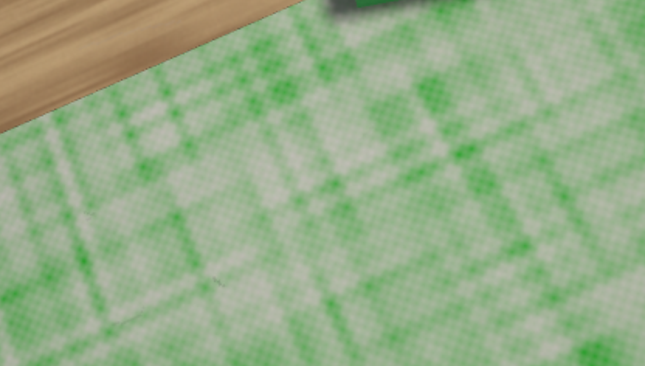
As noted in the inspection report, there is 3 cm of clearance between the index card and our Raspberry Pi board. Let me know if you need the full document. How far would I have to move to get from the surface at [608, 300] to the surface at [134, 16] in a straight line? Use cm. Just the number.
11

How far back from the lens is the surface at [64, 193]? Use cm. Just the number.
19

